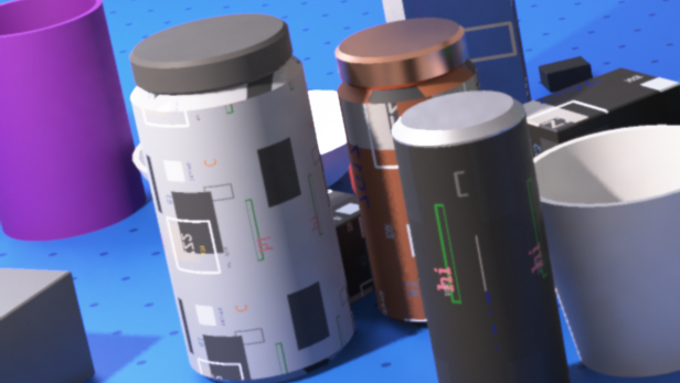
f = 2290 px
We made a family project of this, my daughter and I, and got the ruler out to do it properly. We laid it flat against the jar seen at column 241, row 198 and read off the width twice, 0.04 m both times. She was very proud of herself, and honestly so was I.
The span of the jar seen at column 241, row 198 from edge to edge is 0.04 m.
